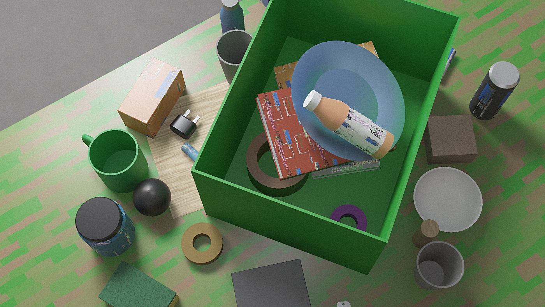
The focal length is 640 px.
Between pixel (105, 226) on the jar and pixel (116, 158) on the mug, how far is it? 186 millimeters
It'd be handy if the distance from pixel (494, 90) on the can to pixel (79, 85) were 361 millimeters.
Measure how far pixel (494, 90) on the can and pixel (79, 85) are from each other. 1487 millimeters
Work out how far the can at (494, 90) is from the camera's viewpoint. 1105 millimeters
